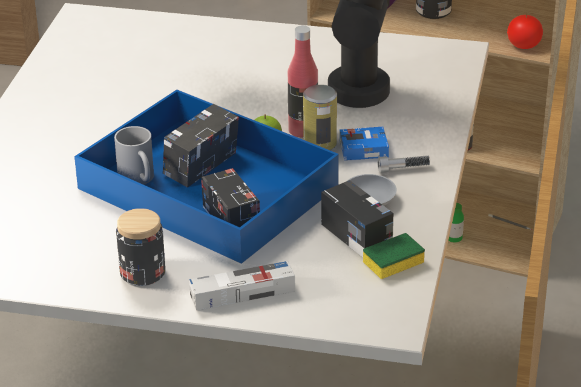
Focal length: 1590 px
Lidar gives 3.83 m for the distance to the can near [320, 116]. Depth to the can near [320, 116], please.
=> 3.83 m
